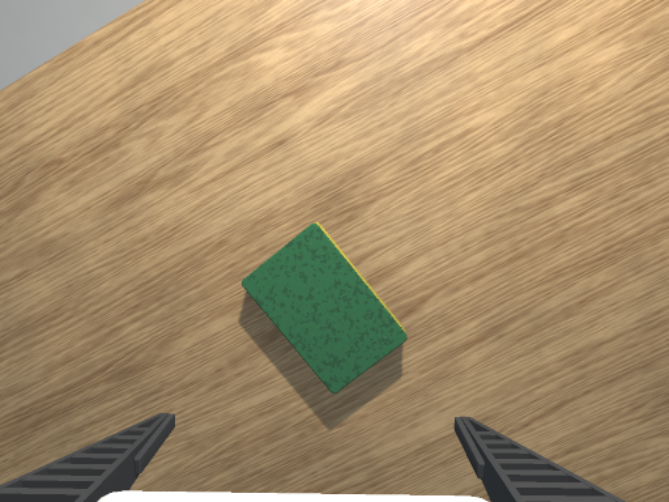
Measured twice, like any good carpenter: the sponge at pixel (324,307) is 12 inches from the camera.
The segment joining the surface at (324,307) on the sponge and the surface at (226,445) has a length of 6 inches.
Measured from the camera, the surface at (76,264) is 13 inches away.
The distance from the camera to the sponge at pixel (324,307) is 12 inches.
